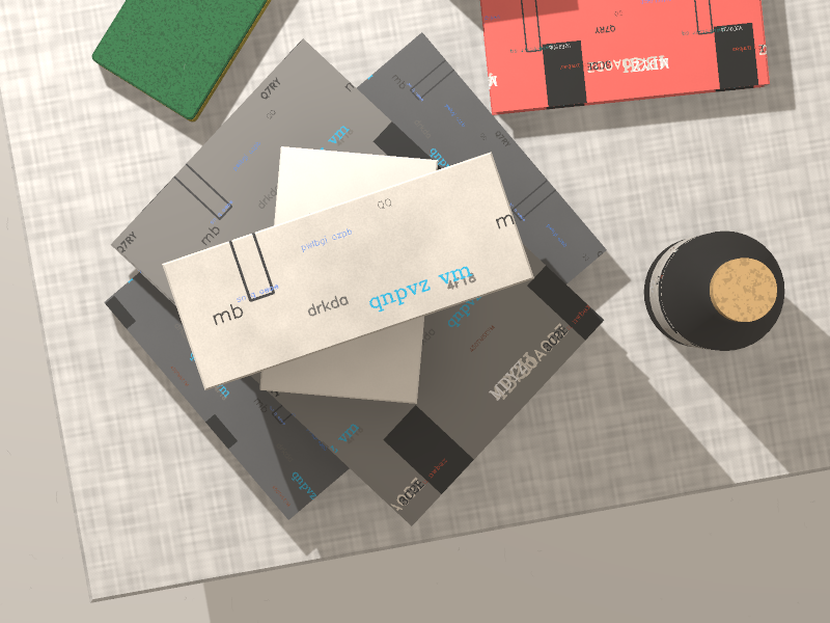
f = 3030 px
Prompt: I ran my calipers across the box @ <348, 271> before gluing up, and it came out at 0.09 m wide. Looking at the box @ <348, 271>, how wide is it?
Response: 0.09 m

